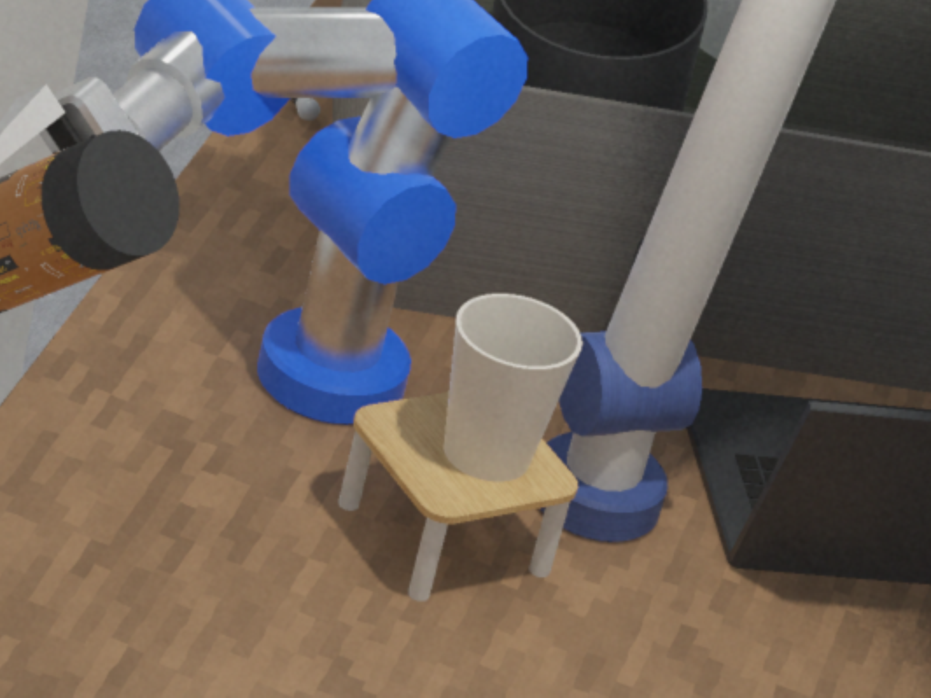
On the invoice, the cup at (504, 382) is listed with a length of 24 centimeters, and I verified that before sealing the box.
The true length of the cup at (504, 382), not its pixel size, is 24 centimeters.
